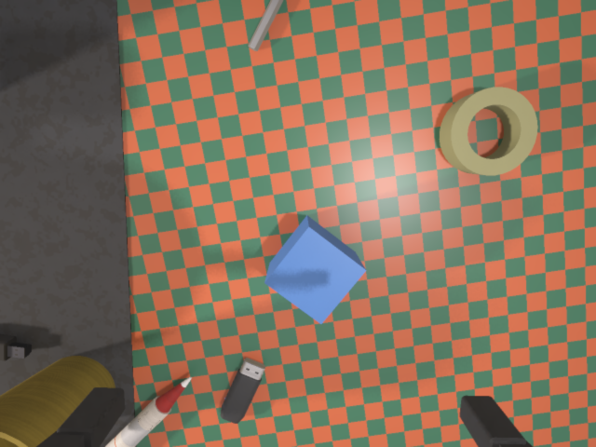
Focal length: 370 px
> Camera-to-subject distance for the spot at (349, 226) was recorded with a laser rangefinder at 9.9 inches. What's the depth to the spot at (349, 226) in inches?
The depth is 9.9 inches.
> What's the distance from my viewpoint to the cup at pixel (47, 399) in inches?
The depth is 8.4 inches.
